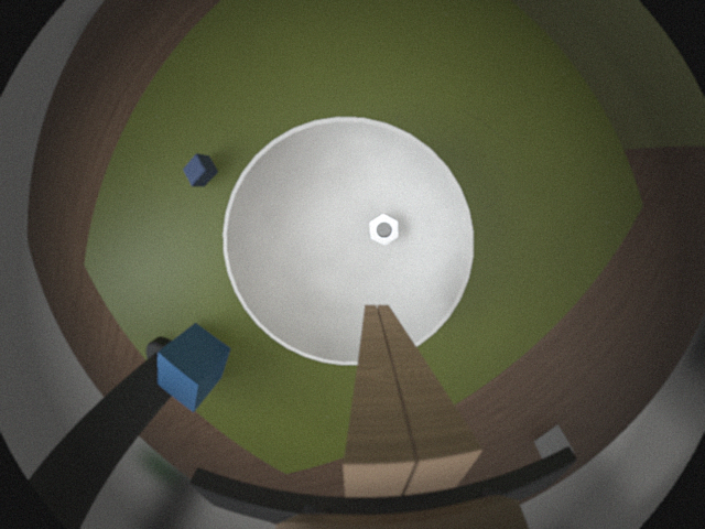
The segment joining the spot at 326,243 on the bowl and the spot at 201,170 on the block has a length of 12.7 cm.
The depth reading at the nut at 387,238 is 17.4 cm.
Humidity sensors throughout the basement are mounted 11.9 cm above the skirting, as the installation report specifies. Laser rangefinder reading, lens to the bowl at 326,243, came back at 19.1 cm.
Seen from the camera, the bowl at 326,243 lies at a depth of 19.1 cm.
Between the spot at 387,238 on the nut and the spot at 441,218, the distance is 4.2 cm.
